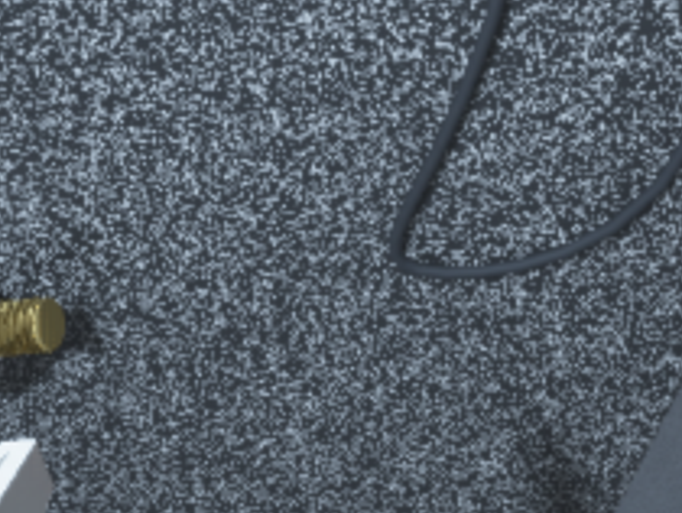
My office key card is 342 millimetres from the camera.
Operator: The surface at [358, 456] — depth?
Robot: 373 millimetres.
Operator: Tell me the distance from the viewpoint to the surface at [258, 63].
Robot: 274 millimetres.
